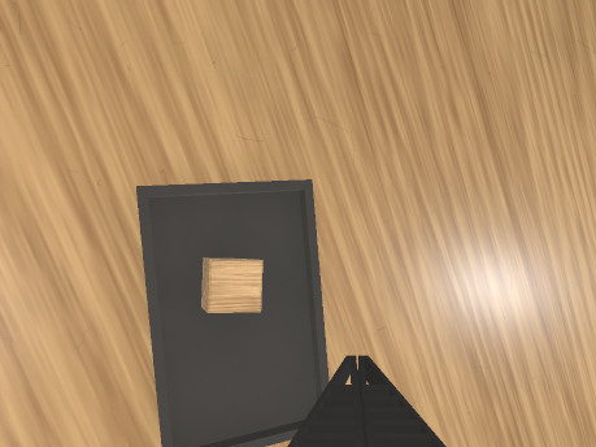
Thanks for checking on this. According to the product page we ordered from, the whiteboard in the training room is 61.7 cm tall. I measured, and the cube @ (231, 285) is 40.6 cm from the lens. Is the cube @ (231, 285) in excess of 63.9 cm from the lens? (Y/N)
N.
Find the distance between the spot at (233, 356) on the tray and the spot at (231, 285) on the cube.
9.1 cm.
